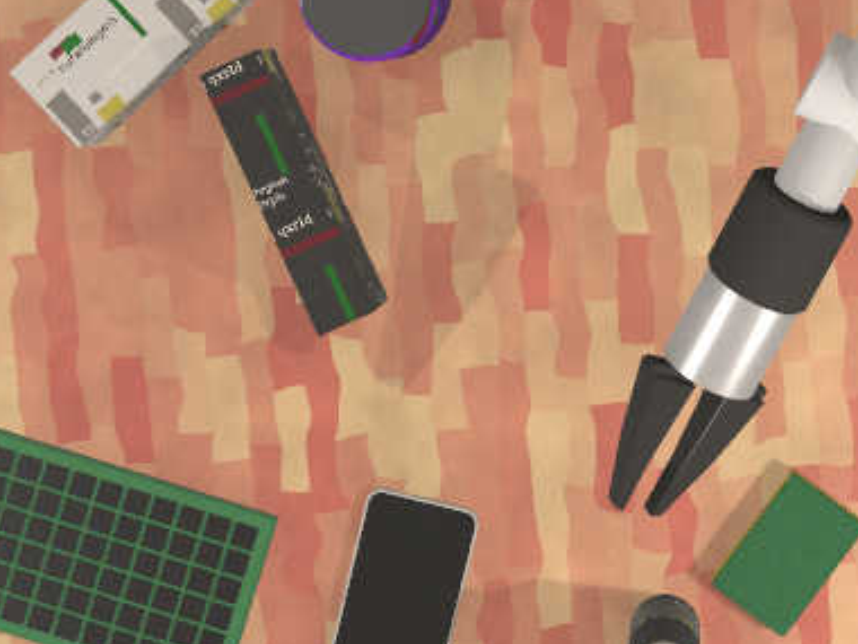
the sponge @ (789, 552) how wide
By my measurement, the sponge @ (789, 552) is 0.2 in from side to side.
Roughly 0.2ft. The 0.2 in figure must have the wrong number or unit.

